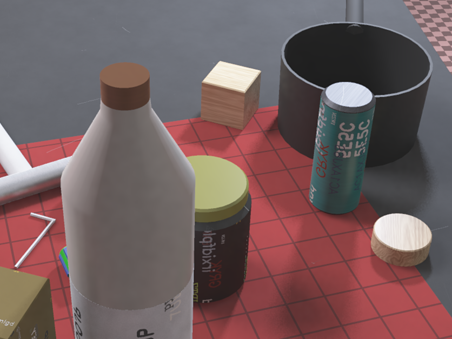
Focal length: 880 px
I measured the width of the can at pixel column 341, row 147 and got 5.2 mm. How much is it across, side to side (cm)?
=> About 5.2 cm, going by the photo. Is 5.2 mm a typo?
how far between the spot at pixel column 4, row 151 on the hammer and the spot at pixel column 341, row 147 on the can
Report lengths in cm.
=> about 36.2 cm
